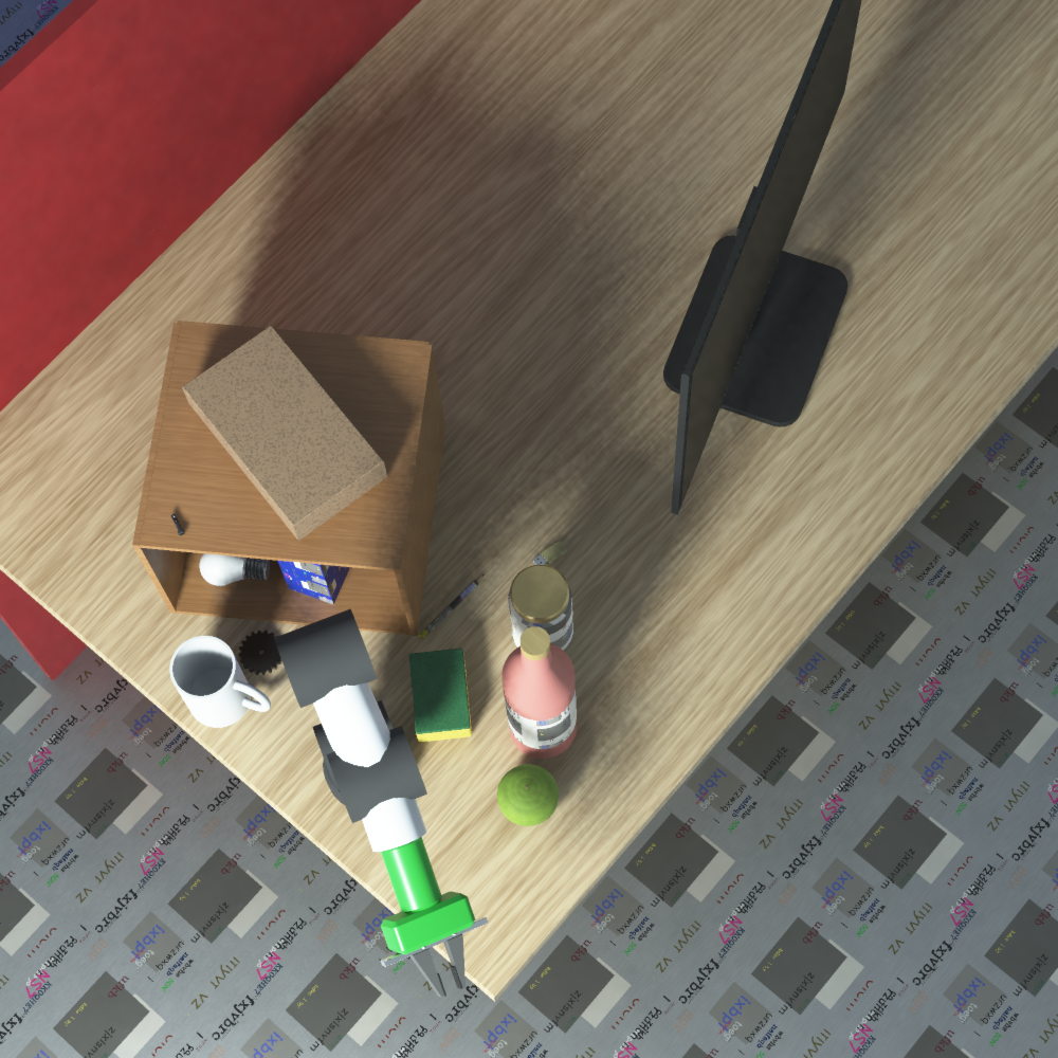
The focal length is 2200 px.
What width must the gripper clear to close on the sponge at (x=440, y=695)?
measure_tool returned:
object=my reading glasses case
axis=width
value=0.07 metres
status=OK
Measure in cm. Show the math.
Depth: about 243.5 cm
Edges: (413, 697), (467, 692)
Size in pixels = sqrt((467 - 413)^2 + (697 - 692)^2) = 54 px
True size = depth * size in pixels / focal length = 243.5 * 54 / 2200 = 6.0 cm
